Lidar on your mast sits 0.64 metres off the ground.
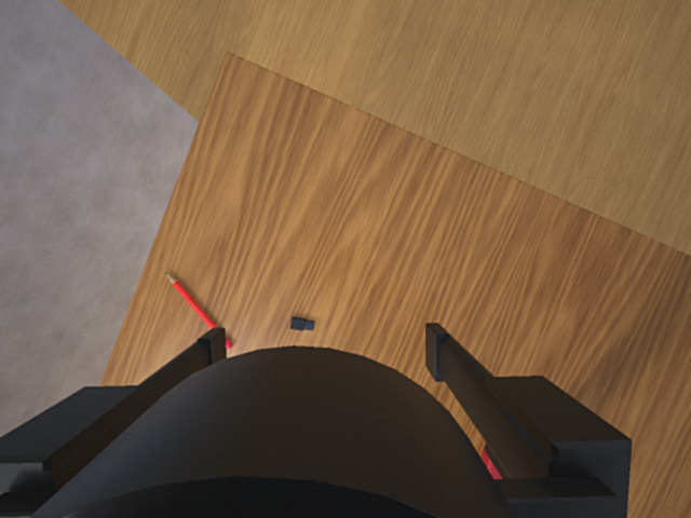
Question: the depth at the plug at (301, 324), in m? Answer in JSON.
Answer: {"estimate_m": 0.374}

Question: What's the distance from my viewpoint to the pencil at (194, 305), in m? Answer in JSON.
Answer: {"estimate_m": 0.368}

